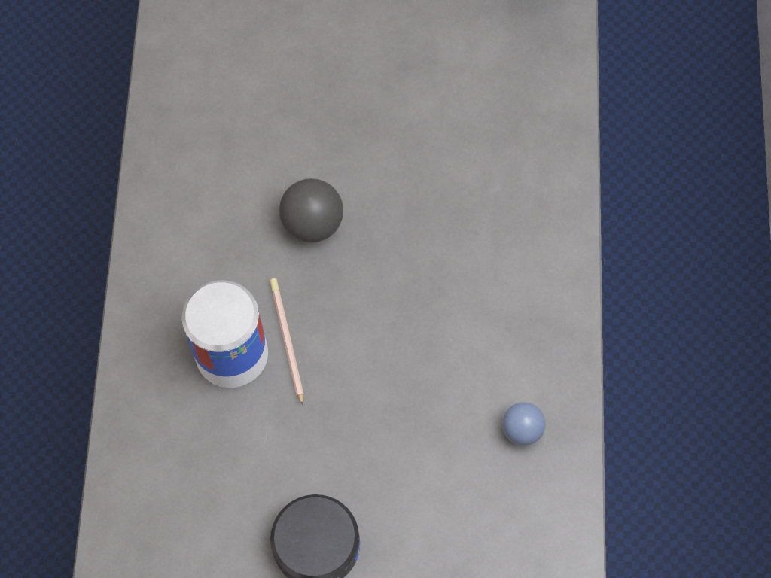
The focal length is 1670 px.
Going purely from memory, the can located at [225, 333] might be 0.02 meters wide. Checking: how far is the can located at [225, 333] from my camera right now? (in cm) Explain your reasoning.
Real span ~ 7.1 cm
Edge pixels: (190, 345), (261, 322)
Apparent span = sqrt((261 - 190)**2 + (345 - 322)**2) = 75 px
Distance from the camera = focal length * real span / apparent span = 1670 * 7.1 / 75 = 158.1 cm
